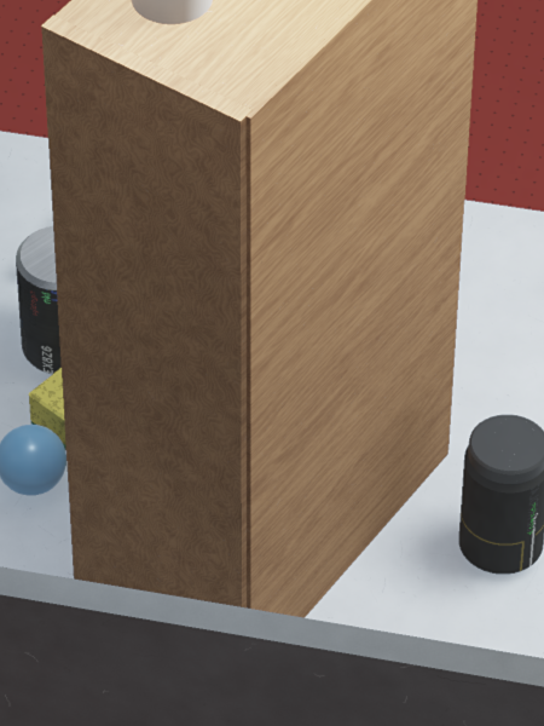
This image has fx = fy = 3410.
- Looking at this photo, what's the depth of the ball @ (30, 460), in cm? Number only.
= 269
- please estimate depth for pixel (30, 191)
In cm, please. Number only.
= 297
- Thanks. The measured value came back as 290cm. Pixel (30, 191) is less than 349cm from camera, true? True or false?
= true
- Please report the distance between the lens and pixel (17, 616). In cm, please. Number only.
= 193
